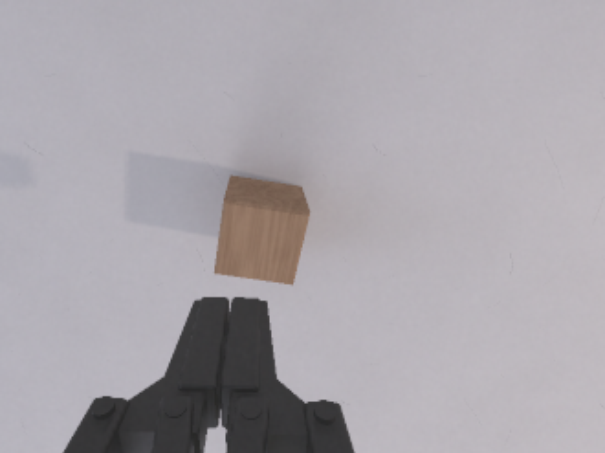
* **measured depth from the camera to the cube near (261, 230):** 14.6 cm.
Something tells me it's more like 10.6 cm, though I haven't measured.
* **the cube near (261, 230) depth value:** 14.6 cm.
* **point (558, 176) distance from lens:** 19 cm.
